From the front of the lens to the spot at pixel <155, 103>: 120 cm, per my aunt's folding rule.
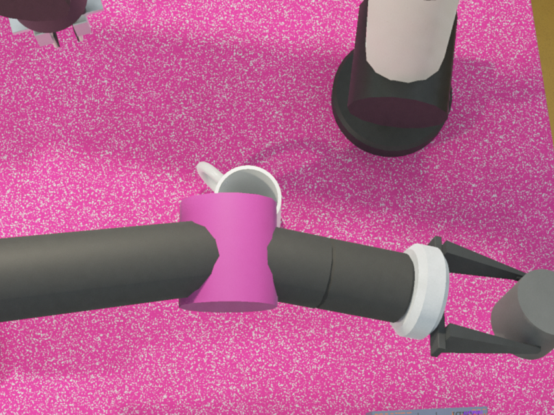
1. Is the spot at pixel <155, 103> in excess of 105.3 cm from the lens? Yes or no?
yes
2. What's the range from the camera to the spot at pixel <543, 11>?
around 199.6 cm
